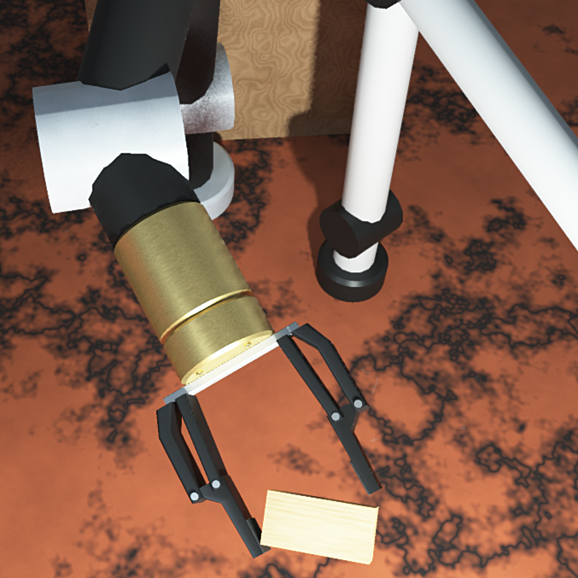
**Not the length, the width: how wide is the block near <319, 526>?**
3.2 cm.

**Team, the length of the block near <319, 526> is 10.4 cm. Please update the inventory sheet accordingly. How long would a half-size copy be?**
5.2 cm.

